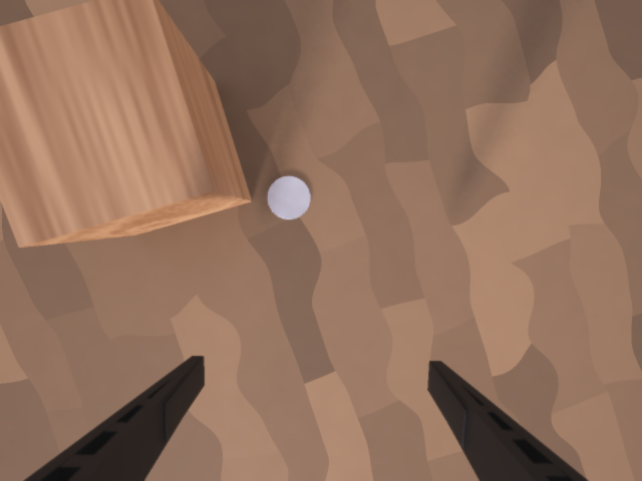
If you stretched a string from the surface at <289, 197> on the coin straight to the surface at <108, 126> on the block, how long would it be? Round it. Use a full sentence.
From the surface at <289, 197> on the coin to the surface at <108, 126> on the block it is 0.07 metres.

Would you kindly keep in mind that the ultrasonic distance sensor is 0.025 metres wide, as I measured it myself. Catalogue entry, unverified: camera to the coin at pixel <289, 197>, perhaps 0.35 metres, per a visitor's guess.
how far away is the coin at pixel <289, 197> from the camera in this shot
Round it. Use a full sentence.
The distance between the lens and the coin at pixel <289, 197> is 0.14 metres.

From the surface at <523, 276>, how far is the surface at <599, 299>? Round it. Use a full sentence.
The distance from the surface at <523, 276> to the surface at <599, 299> is 0.04 metres.

